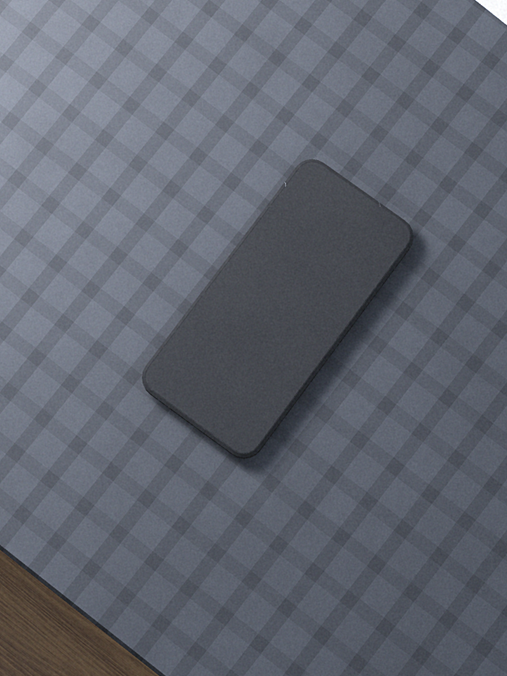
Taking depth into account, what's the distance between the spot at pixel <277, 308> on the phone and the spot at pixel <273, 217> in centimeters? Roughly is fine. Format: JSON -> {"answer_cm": 5}
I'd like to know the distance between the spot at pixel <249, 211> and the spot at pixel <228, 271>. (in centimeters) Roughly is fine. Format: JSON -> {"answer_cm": 4}
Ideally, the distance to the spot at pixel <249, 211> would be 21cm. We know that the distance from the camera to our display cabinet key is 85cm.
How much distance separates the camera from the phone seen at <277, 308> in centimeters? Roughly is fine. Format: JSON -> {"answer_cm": 104}
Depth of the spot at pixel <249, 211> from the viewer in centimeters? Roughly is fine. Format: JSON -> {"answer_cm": 106}
